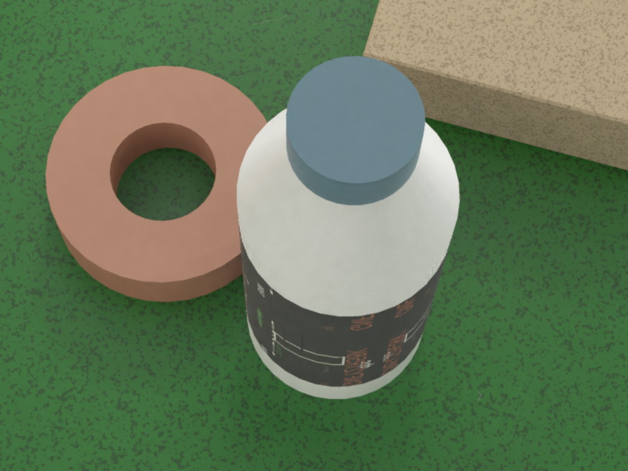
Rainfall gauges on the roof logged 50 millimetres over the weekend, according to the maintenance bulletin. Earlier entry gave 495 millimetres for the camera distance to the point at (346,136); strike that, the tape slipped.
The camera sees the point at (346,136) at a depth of 320 millimetres.
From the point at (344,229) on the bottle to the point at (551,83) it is 134 millimetres.
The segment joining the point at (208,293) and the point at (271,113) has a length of 63 millimetres.
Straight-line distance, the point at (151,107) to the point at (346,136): 148 millimetres.
